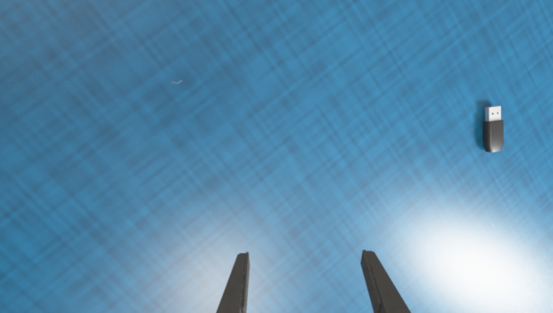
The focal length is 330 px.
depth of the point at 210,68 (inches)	9
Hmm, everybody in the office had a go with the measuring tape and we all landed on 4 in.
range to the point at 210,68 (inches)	4
